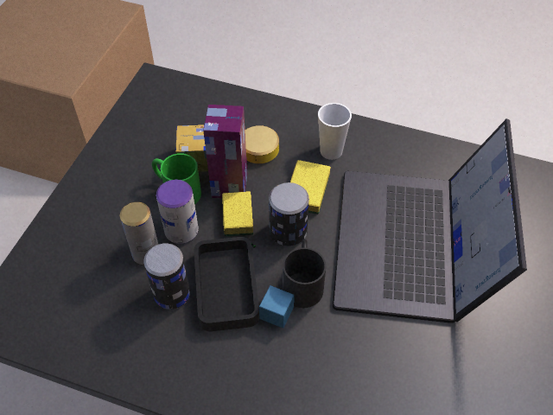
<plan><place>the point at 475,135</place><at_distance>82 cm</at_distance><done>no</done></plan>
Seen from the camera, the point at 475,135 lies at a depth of 272.6 cm.
